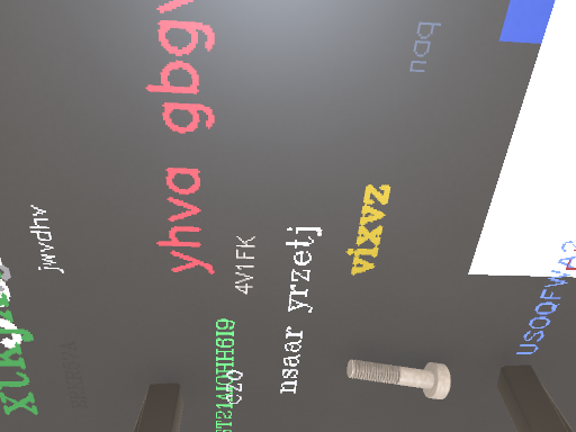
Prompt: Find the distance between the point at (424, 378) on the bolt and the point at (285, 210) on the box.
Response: It comes to 50 millimeters.

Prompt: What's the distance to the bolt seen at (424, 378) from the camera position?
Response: About 118 millimeters from the camera.

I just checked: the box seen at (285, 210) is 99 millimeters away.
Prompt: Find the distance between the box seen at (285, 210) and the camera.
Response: It's 99 millimeters away.

